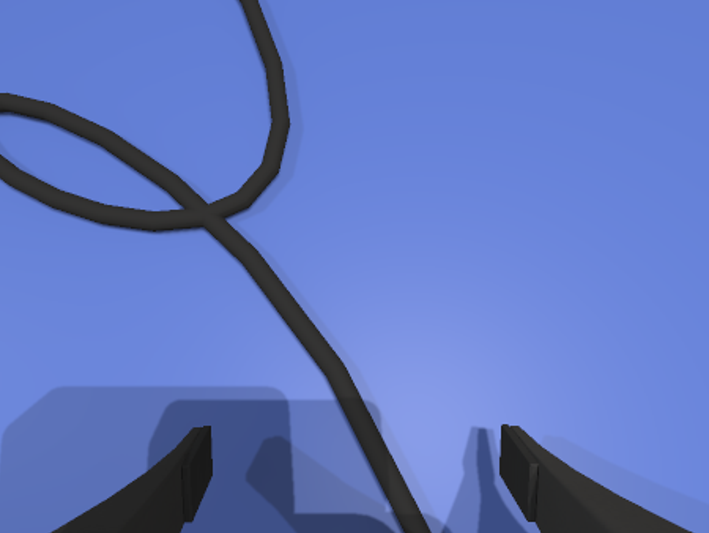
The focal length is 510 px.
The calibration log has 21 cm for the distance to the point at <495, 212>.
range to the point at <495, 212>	21 cm.
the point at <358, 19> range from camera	23.9 cm.
